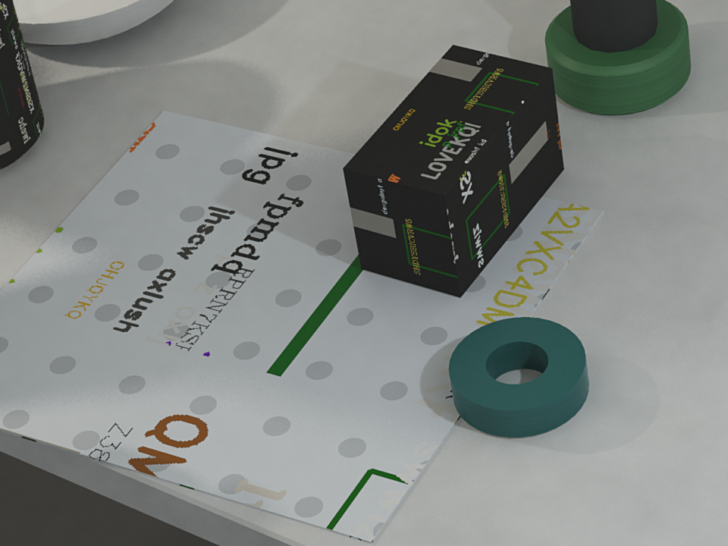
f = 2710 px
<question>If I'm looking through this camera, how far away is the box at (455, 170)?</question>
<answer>approximately 142 centimeters</answer>
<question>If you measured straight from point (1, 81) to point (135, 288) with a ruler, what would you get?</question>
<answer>approximately 16 centimeters</answer>
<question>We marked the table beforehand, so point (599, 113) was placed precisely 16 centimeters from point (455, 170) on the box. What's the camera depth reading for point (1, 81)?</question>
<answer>approximately 152 centimeters</answer>
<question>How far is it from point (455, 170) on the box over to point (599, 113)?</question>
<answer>16 centimeters</answer>
